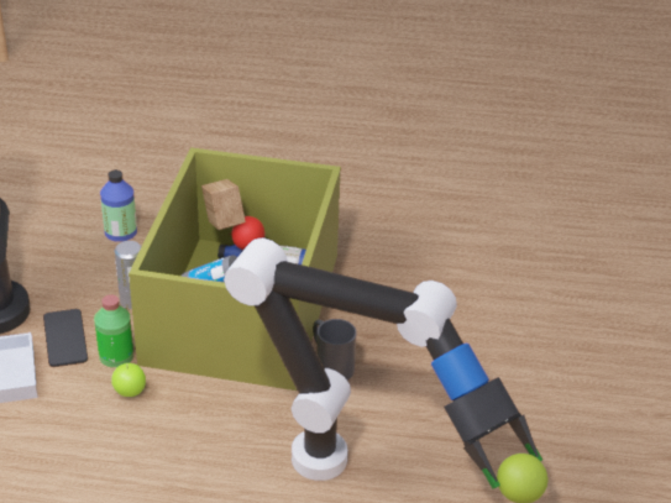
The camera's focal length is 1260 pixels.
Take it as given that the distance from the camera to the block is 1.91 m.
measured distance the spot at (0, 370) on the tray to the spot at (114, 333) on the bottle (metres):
0.18
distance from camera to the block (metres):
1.91
